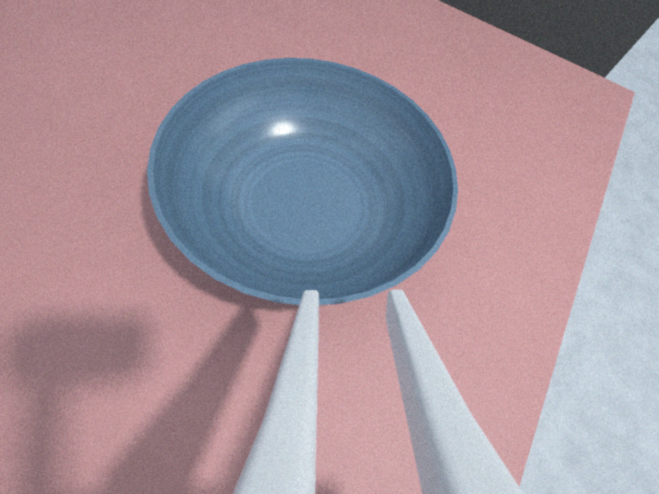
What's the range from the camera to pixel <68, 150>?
25.8 centimeters
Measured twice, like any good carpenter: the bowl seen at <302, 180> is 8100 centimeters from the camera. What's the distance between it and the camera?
I think there's been a mix-up: it looks like 26.5 centimeters, not 8100 centimeters.
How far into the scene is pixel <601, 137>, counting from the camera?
33 centimeters
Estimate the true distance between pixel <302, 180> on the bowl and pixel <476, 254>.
13.1 centimeters
